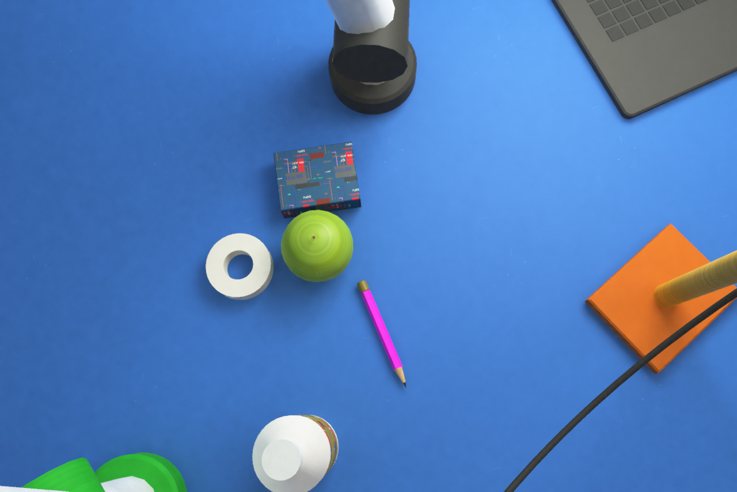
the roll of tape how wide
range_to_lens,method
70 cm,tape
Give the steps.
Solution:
Distance from the camera = 70.0 cm, as given
Opposite edges: (216, 243), (263, 290)
Apparent size = √((263 - 216)² + (290 - 243)²) = 66 px
Focal length ≈ 660 px
True size = distance from the camera × apparent size / focal length = 70.0 × 66 / 660 = 7.0 cm
